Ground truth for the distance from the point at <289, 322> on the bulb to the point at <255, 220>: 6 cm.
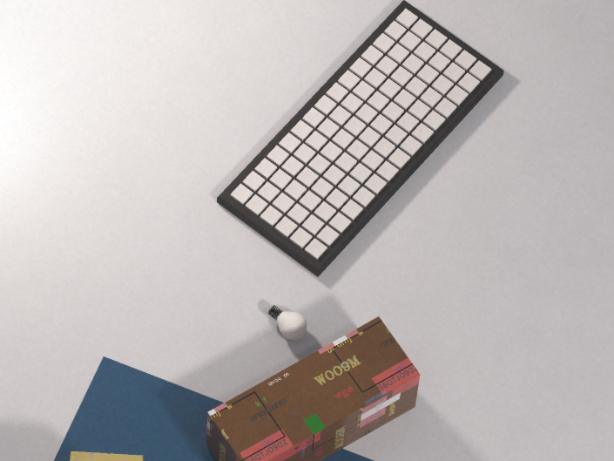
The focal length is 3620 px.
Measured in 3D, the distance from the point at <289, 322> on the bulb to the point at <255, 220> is 6 cm.
